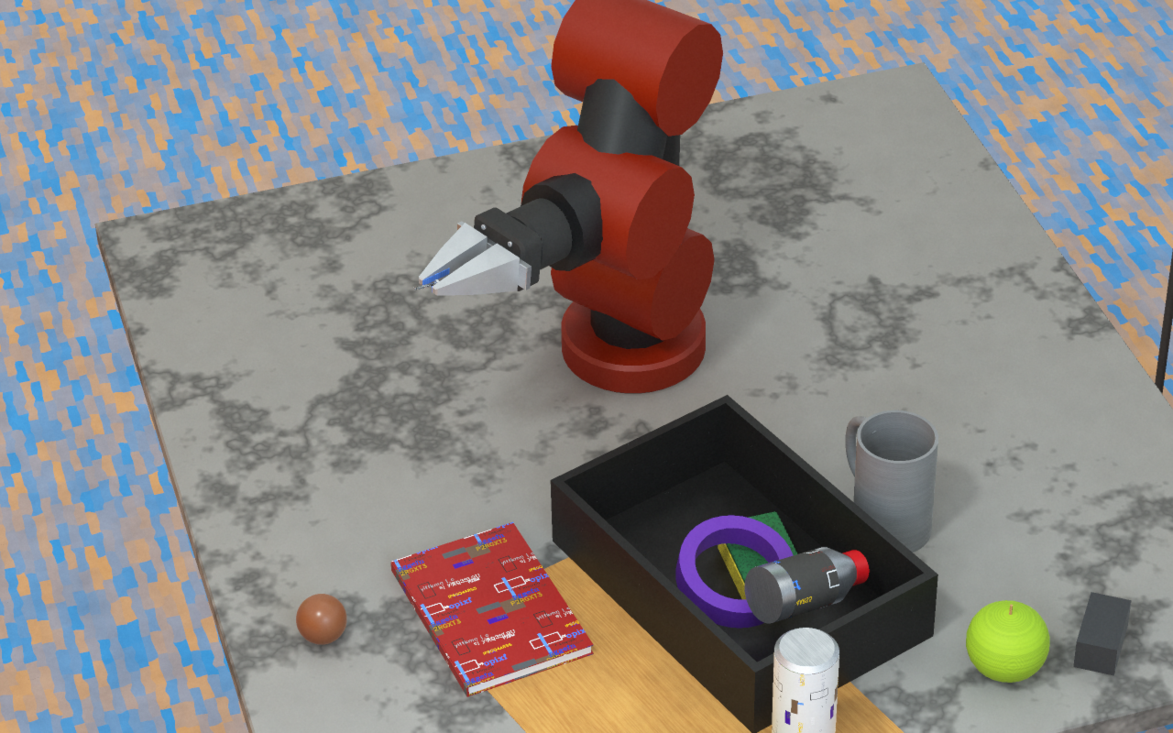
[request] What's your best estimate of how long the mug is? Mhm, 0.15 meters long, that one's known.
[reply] 0.15 meters.
